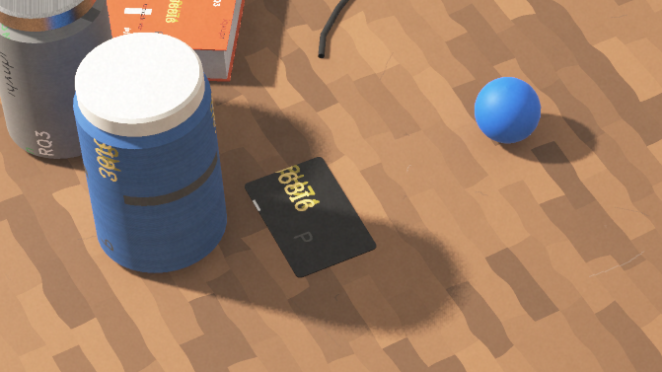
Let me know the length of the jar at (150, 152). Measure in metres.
0.15 meters

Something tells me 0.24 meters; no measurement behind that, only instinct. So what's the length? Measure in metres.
0.15 meters

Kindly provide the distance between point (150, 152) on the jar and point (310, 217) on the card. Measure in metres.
0.15 meters

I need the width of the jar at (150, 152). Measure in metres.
0.08 meters

